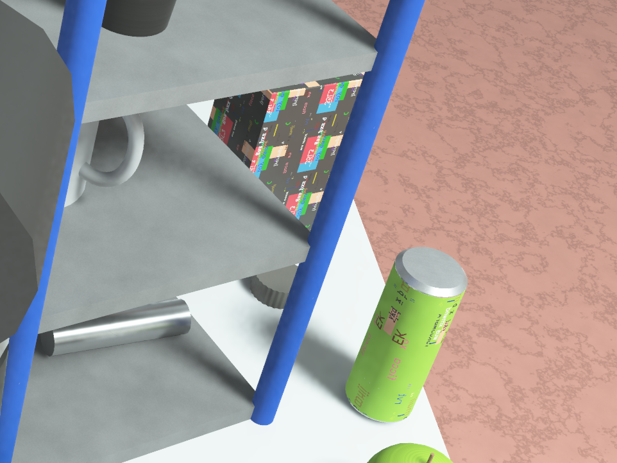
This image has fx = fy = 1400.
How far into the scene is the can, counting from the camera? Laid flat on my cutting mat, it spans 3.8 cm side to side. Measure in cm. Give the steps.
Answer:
Physical size ≈ 3.8 cm (from the question)
Endpoints: (370, 321), (439, 348)
Apparent size = √((439 − 370)² + (348 − 321)²) = 74 px
Depth = focal length × physical size ÷ apparent size = 1400 × 3.8 ÷ 74 = 71.9 cm
